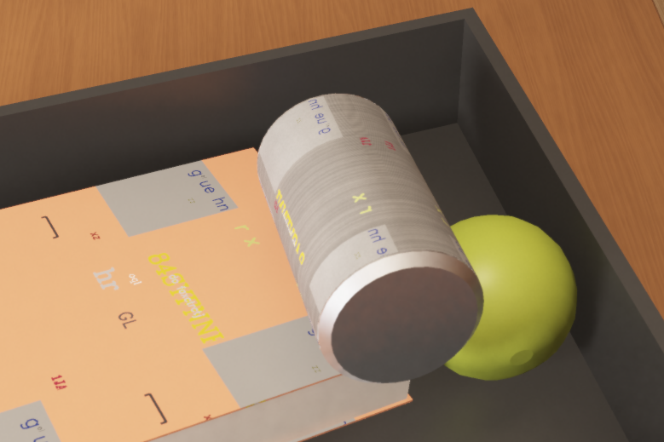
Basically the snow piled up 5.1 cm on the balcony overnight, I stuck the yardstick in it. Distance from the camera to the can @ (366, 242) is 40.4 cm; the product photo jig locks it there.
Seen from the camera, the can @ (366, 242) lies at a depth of 40.4 cm.
